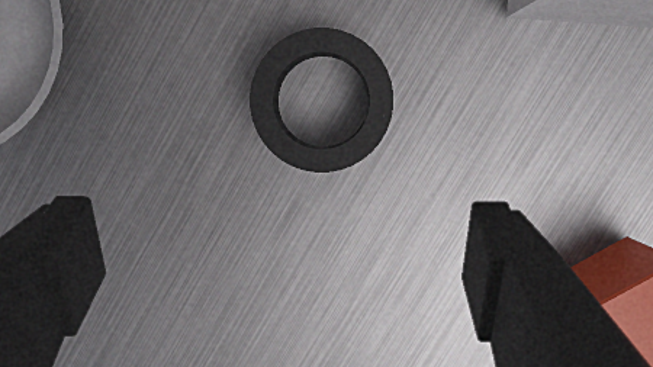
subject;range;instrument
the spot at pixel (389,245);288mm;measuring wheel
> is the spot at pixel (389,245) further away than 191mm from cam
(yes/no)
Yes.
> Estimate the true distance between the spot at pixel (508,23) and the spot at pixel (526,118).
41mm.
